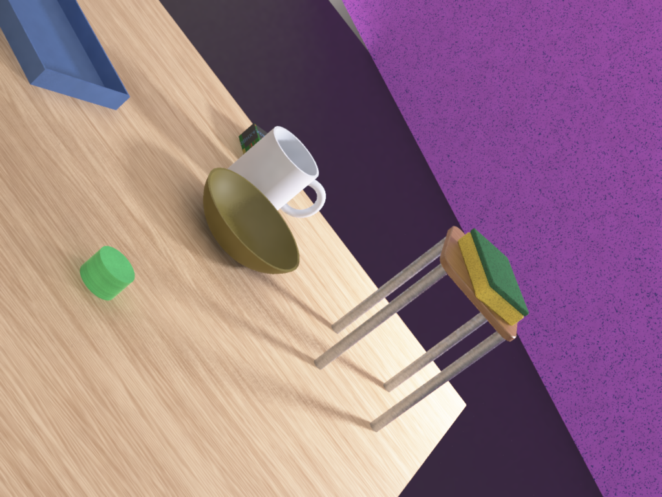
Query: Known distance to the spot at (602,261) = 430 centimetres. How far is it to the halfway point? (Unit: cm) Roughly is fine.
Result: 215
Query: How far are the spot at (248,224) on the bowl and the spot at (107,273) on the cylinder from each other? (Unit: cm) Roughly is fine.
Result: 32
